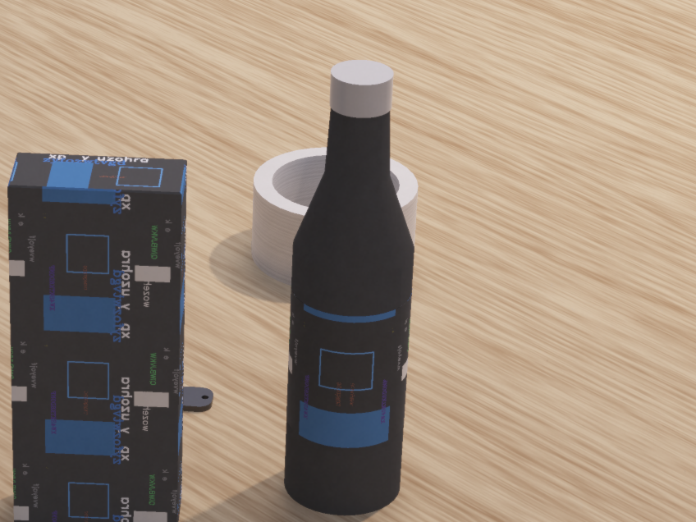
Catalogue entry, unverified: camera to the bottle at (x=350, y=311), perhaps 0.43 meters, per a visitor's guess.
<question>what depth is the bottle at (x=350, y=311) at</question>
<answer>1.28 meters</answer>
